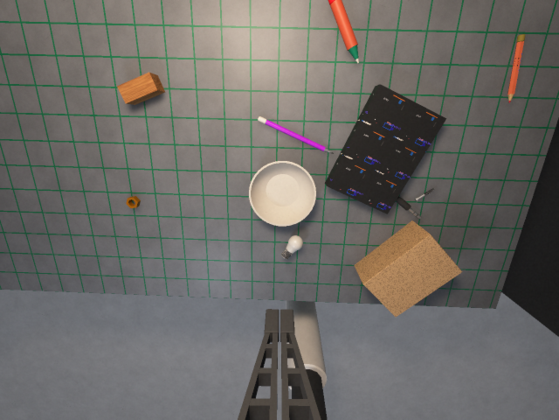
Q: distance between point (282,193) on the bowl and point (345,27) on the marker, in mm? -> 265mm or so.
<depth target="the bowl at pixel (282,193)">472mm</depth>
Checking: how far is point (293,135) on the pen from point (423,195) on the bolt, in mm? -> It comes to 248mm.
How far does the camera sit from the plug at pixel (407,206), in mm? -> That's 466mm.
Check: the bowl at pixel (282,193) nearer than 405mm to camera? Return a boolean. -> False
